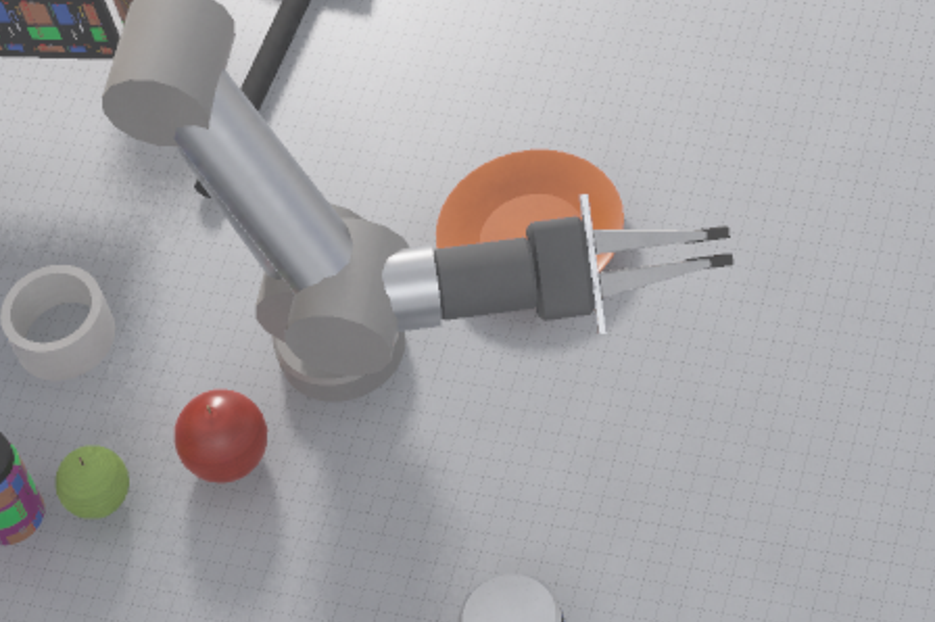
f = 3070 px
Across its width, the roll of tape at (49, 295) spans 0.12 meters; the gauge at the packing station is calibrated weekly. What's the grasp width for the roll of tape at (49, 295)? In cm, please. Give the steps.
Physical size ≈ 12.0 cm (as stated)
No estimate is needed, so the answer is 12.0 cm.
